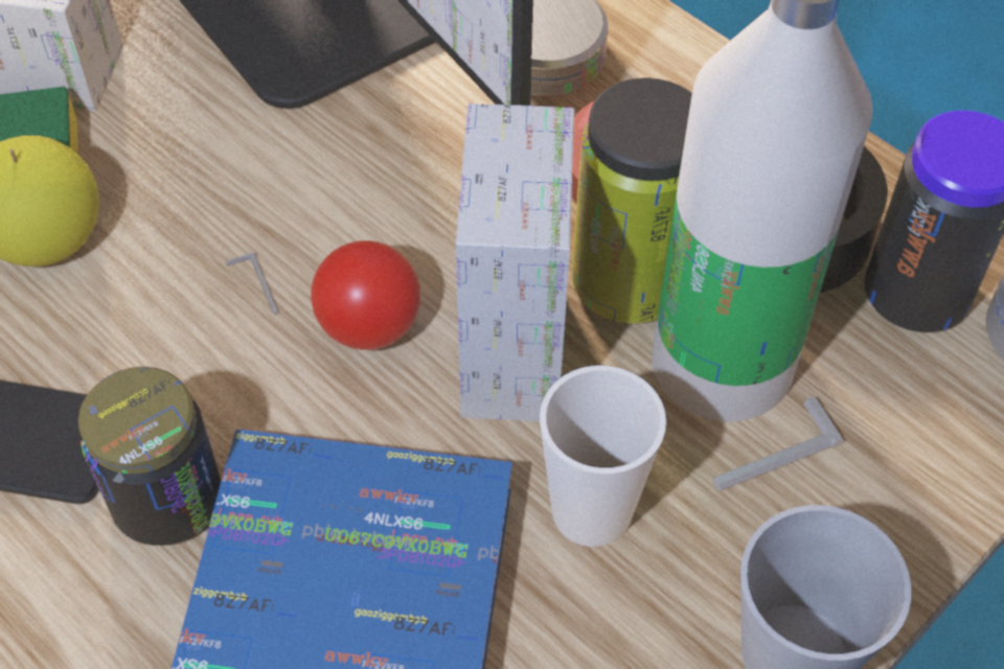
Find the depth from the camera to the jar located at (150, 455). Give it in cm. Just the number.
79.2
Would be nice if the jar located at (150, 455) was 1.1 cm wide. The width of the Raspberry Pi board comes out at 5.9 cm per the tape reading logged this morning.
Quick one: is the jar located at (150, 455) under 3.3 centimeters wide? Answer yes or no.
No.
